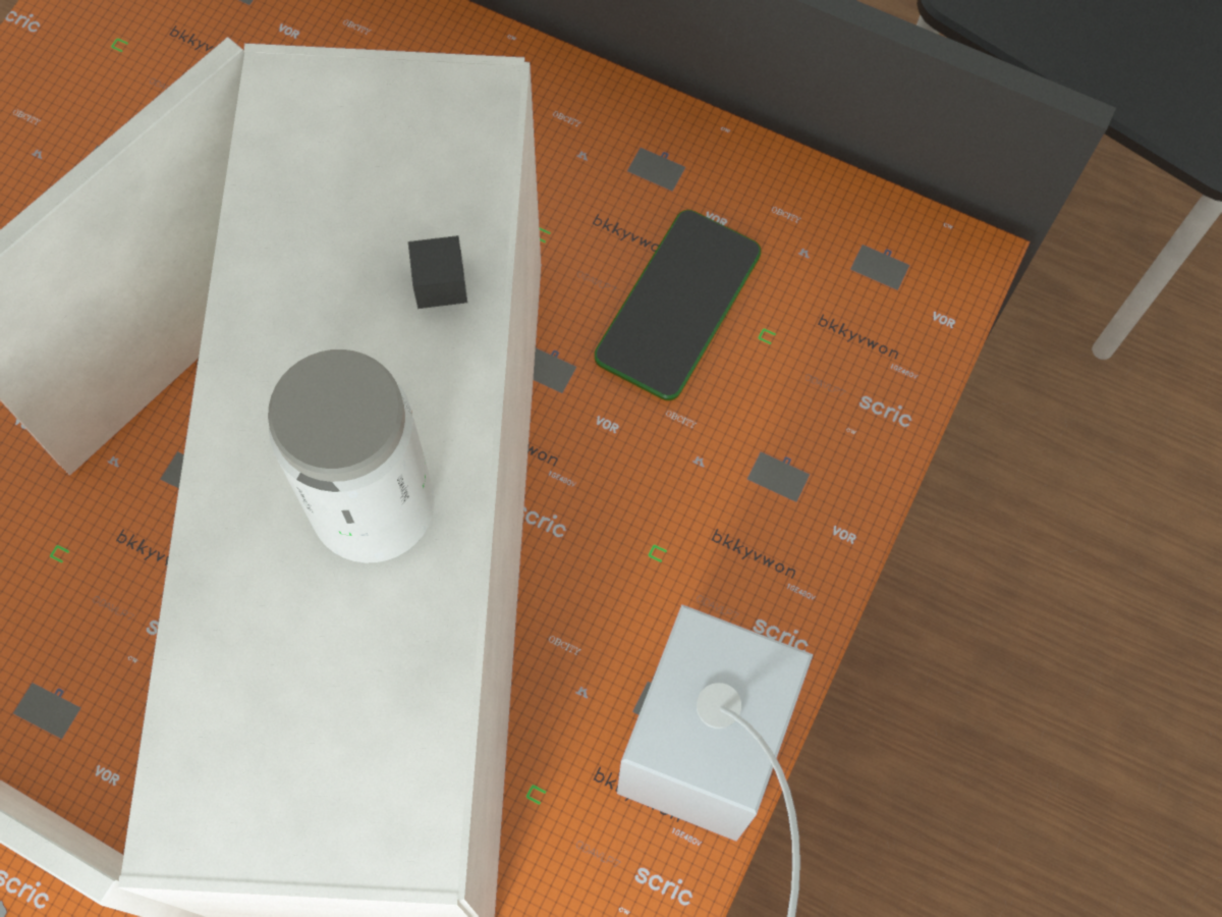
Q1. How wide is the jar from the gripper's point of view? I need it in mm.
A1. 67 millimetres

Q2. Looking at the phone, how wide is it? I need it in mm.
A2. 74 millimetres

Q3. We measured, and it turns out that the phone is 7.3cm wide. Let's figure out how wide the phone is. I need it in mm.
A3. 73 millimetres

